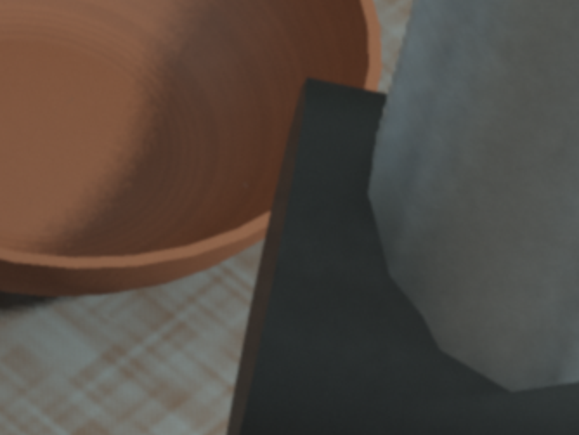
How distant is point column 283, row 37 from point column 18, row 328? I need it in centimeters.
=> Approx. 10.1 cm.
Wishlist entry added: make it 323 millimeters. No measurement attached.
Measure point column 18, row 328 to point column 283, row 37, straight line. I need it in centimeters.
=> Approx. 10.1 cm.
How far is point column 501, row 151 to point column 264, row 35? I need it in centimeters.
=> Approx. 34.1 cm.
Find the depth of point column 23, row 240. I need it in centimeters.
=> Approx. 104.3 cm.
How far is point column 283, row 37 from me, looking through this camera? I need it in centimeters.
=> Approx. 107.4 cm.
